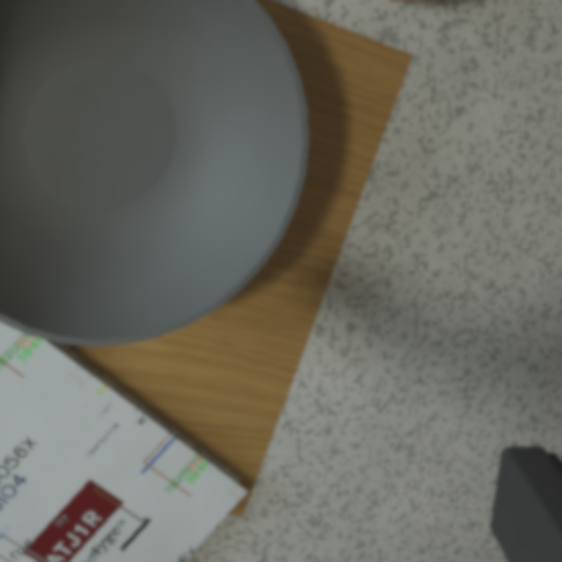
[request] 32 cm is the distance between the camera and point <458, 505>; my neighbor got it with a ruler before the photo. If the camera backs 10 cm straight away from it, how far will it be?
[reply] 42 cm
